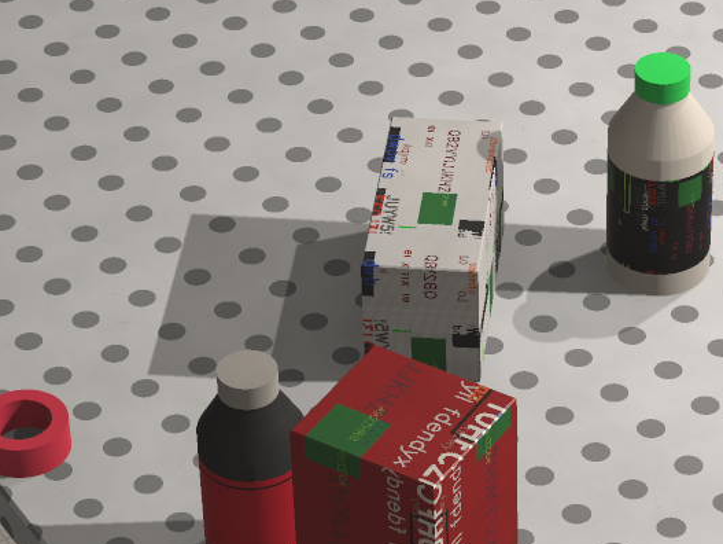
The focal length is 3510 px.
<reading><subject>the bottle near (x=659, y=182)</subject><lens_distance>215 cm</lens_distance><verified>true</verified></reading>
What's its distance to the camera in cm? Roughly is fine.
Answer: 215 cm.
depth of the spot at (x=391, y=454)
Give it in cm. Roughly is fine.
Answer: 176 cm.
